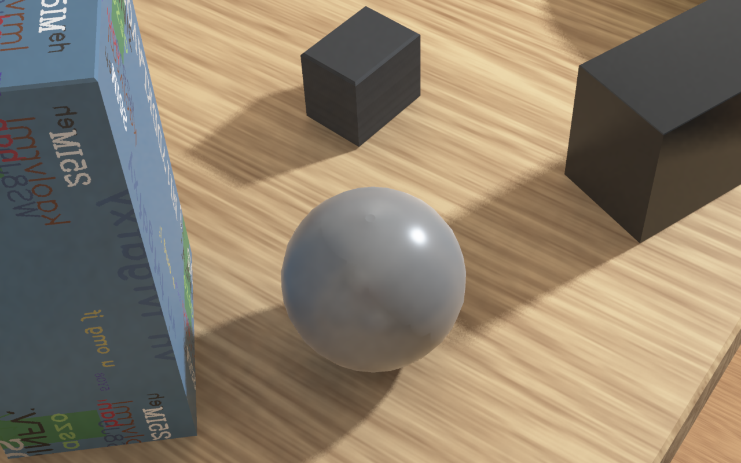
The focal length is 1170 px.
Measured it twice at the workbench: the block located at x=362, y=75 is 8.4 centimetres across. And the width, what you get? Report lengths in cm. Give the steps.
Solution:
Real size = 8.4 cm (as stated)
So the width is 8.4 cm.
